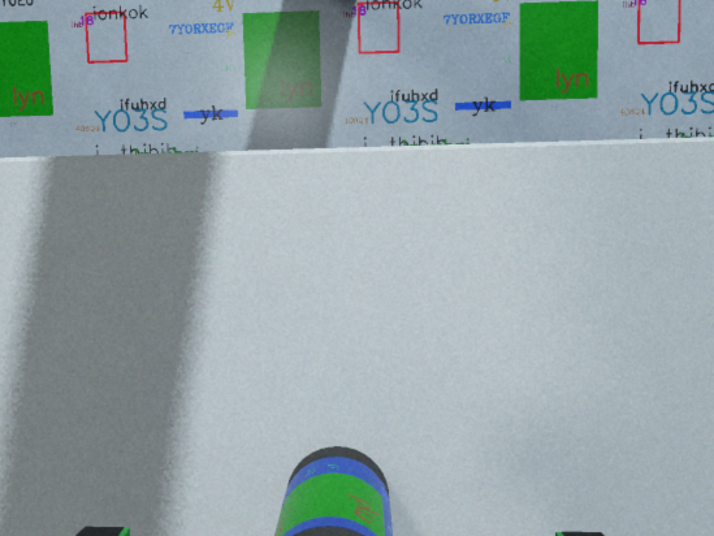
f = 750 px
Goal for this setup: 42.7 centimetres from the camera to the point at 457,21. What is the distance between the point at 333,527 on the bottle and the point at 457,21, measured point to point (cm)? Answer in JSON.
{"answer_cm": 84.3}
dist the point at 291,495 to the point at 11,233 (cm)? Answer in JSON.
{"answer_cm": 17.6}
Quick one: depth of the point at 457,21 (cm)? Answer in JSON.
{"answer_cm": 98.5}
